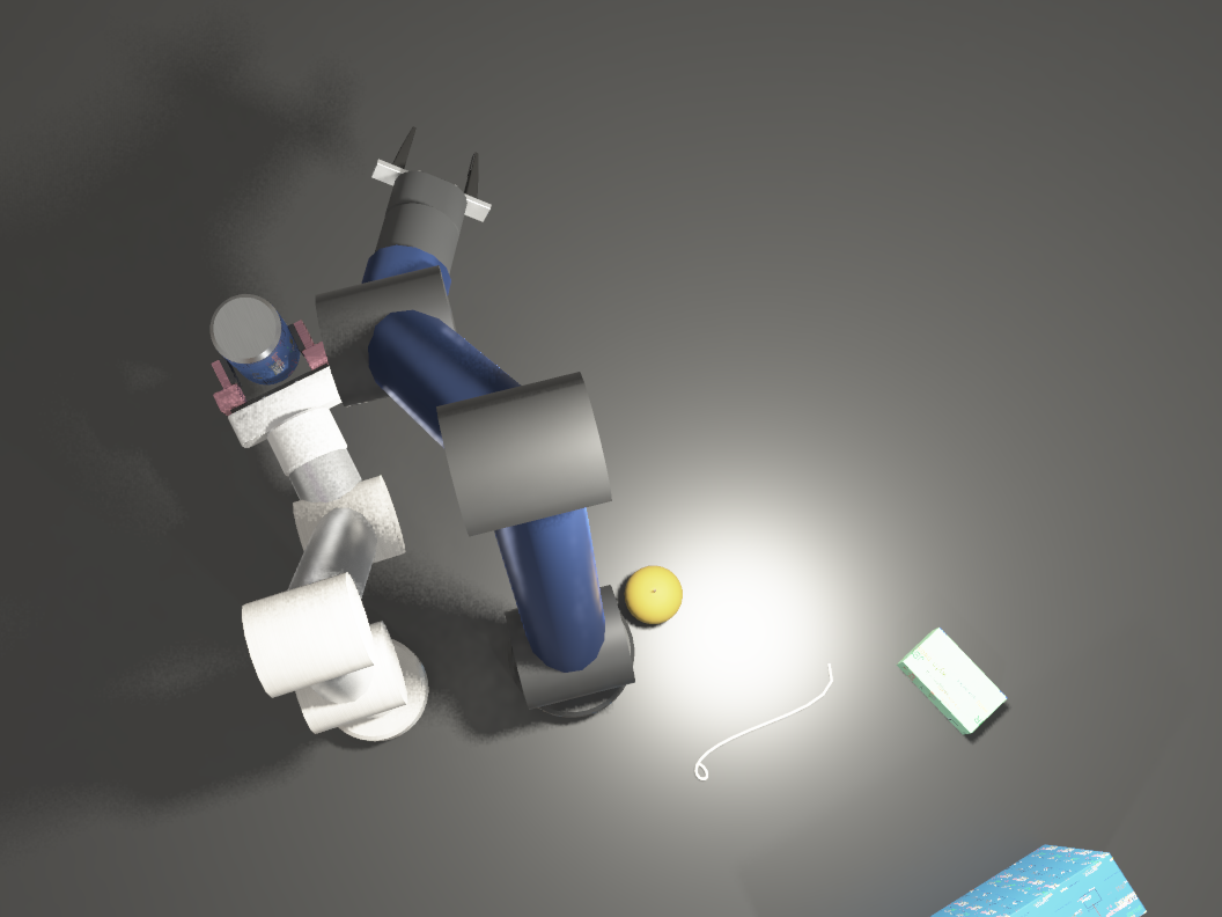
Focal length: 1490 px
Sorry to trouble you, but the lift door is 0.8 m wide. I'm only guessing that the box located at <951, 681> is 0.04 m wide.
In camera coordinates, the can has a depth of 1.38 m.
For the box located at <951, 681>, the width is 0.06 m.
